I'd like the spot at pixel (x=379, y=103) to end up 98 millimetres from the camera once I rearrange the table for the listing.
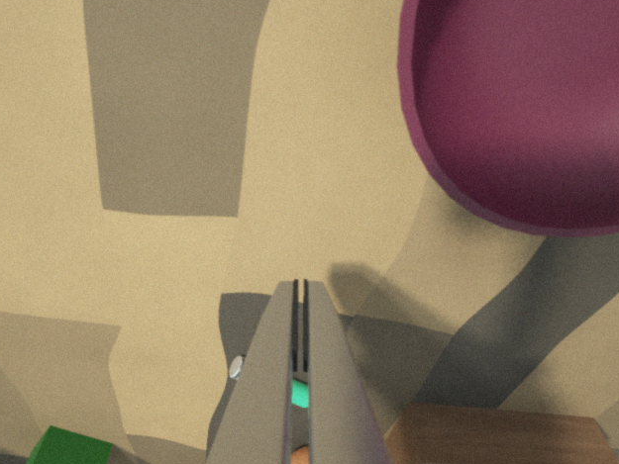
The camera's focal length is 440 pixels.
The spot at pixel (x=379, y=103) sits 132 millimetres from the camera.
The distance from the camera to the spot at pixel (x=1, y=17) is 115 millimetres.
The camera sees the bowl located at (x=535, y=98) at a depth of 129 millimetres.
